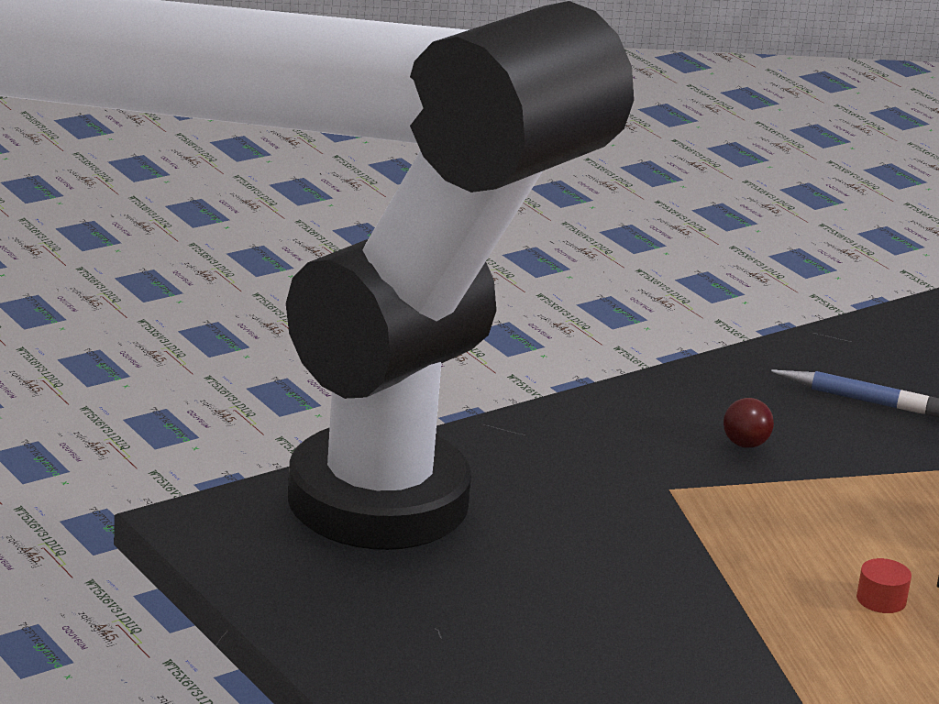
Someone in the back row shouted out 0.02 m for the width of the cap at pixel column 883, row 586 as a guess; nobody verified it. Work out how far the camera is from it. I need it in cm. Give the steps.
True size ≈ 3.5 cm
Endpoints: (859, 581), (908, 590)
Size in pixels = √((908 − 859)² + (590 − 581)²) = 50 px
Focal length ≈ 2550 px
Distance = focal length × true size / size in pixels = 2550 × 3.5 / 50 = 178.5 cm
